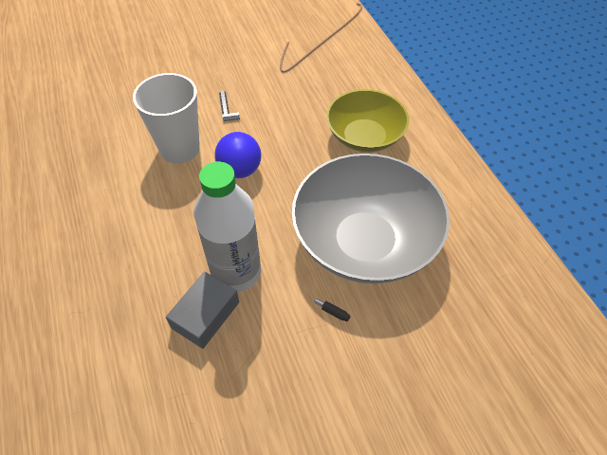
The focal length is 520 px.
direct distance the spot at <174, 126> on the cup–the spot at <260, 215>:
6 in.
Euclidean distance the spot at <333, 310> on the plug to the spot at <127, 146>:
14 in.
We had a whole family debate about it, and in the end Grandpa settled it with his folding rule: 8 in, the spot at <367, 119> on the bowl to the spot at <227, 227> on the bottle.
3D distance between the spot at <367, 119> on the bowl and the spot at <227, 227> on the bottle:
8 in.
